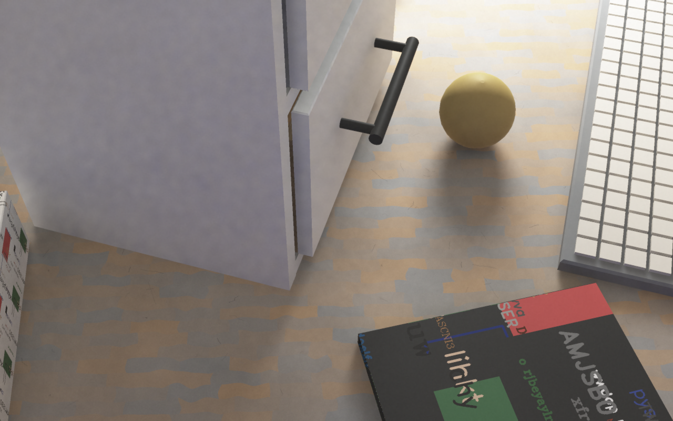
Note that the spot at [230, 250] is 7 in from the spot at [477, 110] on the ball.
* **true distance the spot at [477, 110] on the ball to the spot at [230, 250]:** 7 in
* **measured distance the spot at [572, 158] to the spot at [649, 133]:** 2 in
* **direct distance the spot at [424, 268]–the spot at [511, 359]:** 3 in
